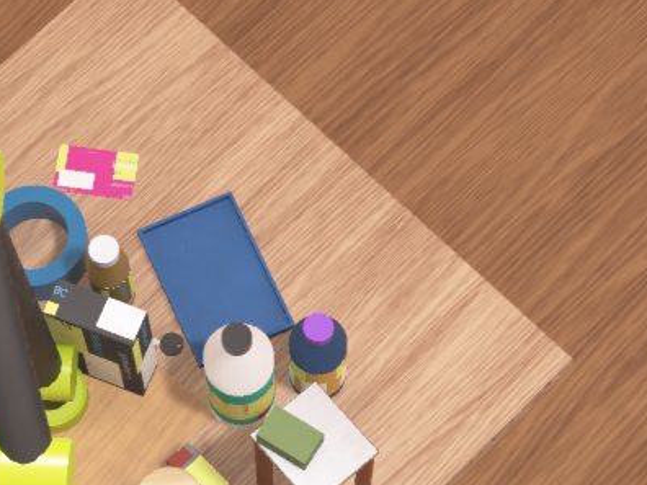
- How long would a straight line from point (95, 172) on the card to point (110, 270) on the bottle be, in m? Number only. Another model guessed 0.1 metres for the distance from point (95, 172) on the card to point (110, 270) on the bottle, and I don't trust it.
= 0.2
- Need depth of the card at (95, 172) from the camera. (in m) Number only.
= 2.39
